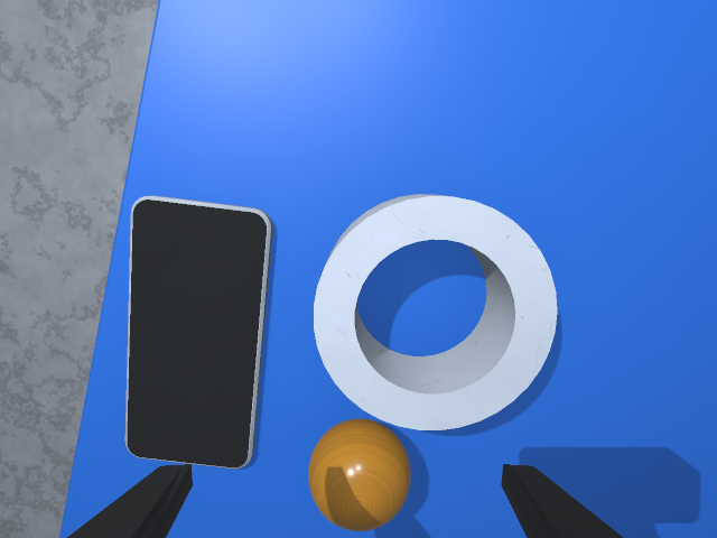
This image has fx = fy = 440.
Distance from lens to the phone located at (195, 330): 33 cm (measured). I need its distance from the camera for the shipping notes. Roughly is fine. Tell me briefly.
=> Depth: 33 cm.
